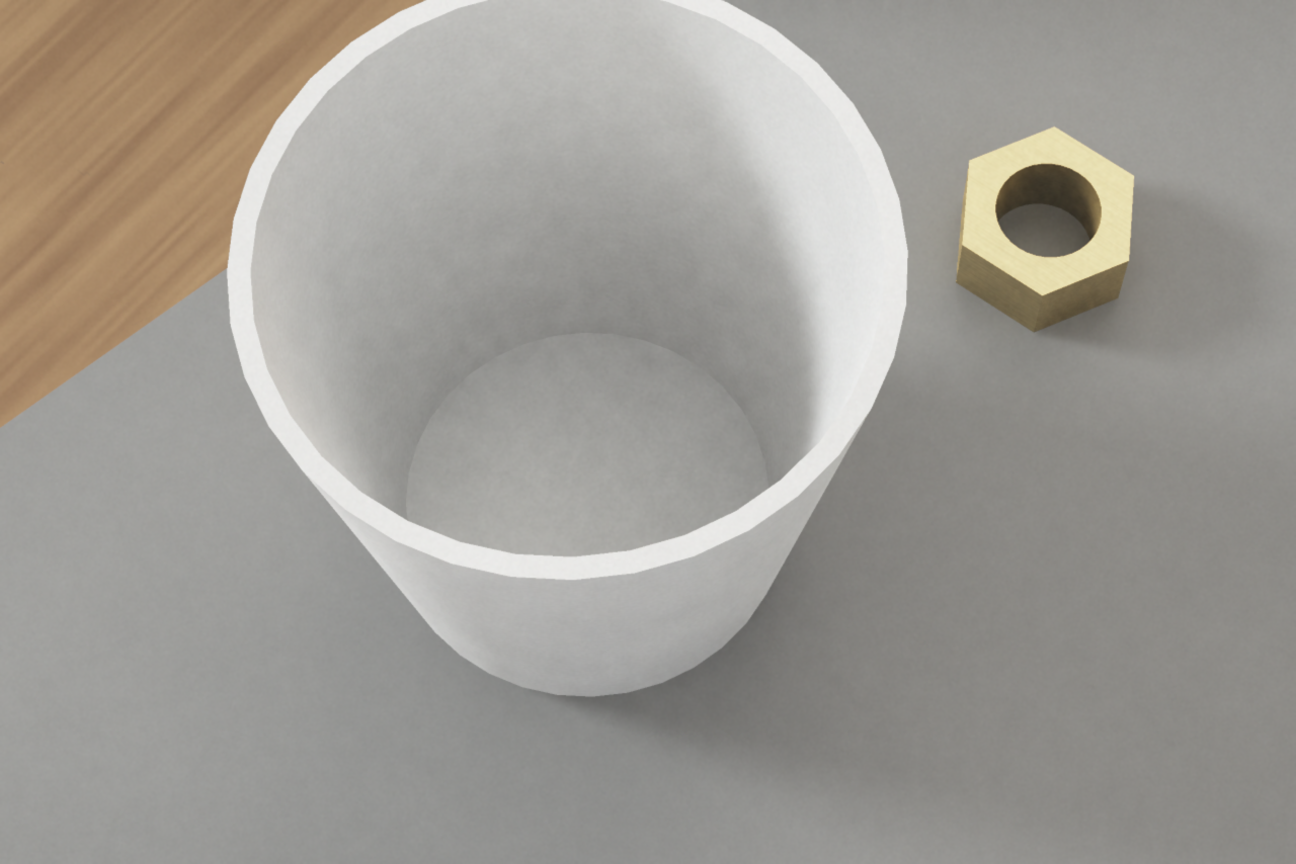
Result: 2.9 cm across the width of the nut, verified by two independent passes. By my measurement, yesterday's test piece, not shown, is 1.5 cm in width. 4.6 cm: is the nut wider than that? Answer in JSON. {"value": false}
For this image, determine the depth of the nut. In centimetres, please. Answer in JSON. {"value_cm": 54.8}
